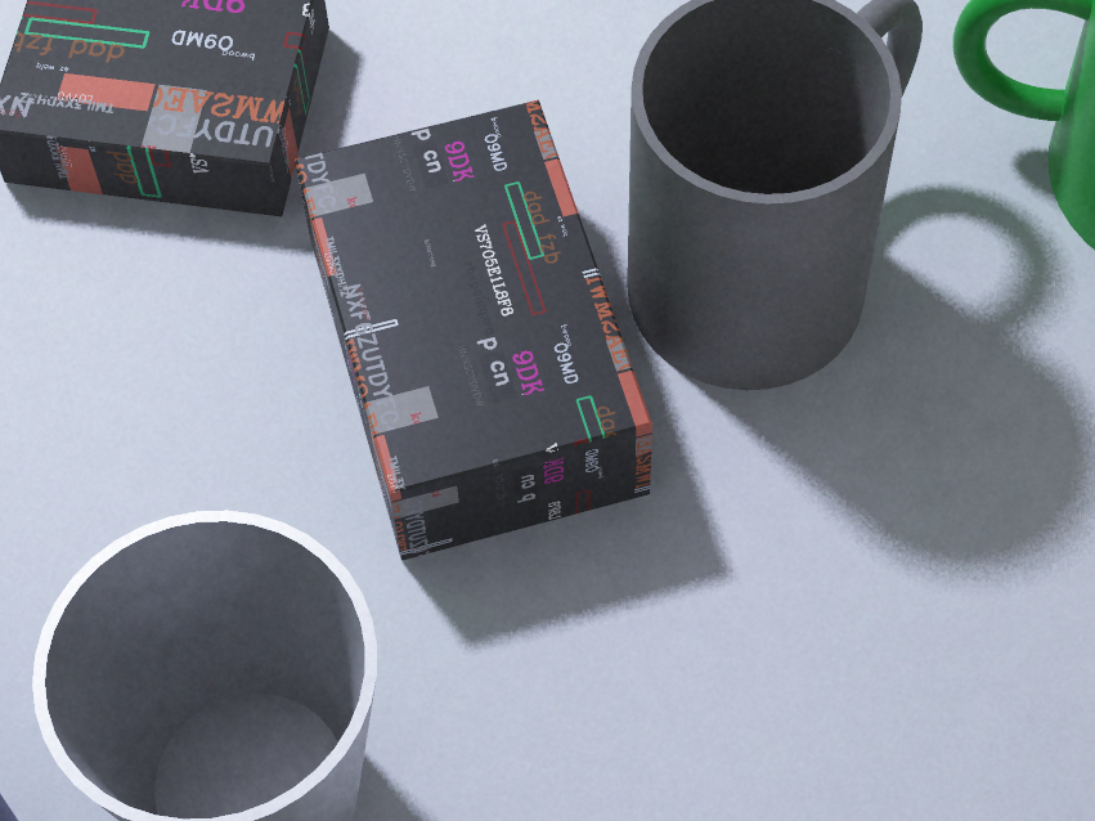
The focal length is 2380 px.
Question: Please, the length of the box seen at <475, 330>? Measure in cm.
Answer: Approximately 12.2 cm.

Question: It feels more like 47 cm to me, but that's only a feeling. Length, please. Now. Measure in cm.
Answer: Approximately 12.2 cm.

